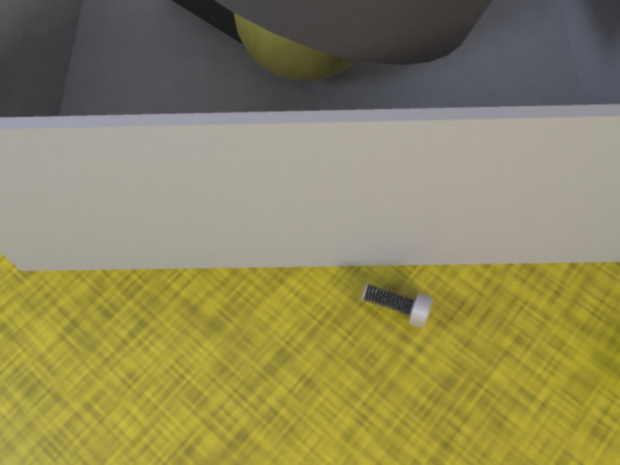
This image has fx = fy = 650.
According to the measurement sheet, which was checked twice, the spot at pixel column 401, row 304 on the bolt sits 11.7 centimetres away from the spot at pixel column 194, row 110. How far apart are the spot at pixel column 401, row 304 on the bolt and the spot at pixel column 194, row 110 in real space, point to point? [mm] 117
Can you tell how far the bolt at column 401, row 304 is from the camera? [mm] 220
